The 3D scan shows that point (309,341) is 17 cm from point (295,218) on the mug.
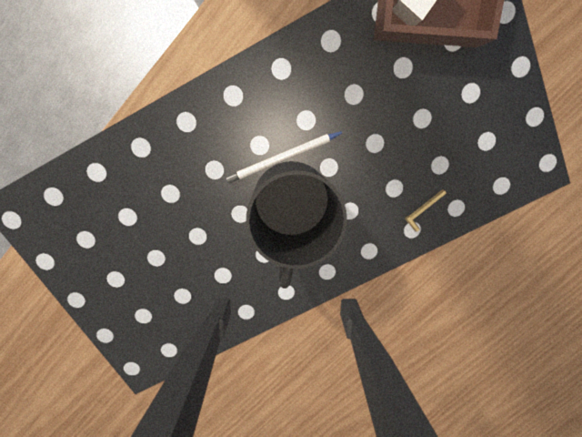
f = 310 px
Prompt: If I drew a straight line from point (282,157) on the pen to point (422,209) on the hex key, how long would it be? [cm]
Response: Approx. 17.2 cm

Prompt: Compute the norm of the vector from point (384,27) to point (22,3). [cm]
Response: Approx. 136.3 cm

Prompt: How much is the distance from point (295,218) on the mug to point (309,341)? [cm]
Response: 17 cm

